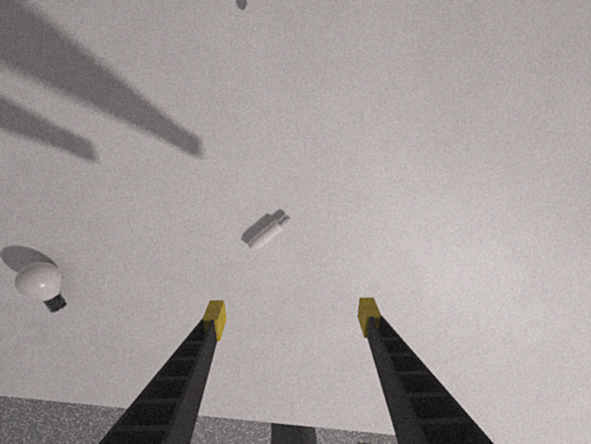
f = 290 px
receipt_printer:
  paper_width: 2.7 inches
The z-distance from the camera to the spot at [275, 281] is 11.2 inches.
